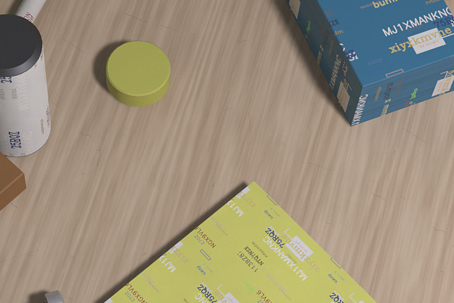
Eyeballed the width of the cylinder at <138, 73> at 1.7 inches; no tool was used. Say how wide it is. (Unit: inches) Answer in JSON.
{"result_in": 2}
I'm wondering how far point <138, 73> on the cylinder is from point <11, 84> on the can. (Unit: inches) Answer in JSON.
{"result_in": 5.9}
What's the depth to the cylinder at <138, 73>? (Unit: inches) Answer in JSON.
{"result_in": 44.4}
